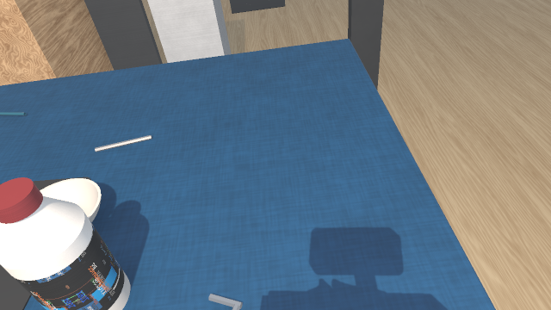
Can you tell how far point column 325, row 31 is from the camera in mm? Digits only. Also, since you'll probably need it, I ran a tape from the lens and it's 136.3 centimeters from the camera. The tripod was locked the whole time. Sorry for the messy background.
1363
